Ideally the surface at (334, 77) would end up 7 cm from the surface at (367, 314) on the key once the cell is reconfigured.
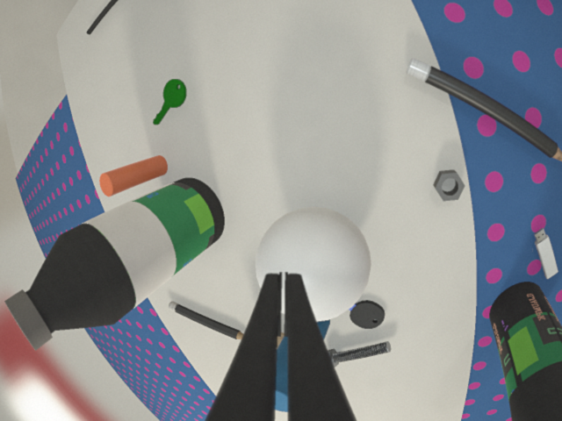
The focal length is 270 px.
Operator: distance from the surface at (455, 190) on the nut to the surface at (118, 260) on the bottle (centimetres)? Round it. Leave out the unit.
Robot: 19
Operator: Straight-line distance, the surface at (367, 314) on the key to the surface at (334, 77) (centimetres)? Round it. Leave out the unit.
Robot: 17
